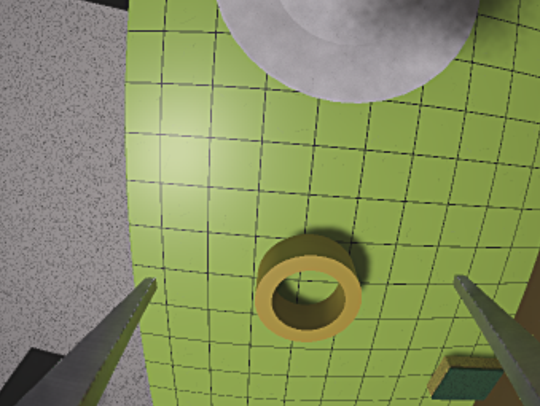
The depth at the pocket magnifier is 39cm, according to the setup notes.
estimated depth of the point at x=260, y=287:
39cm
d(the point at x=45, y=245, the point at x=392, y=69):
146cm
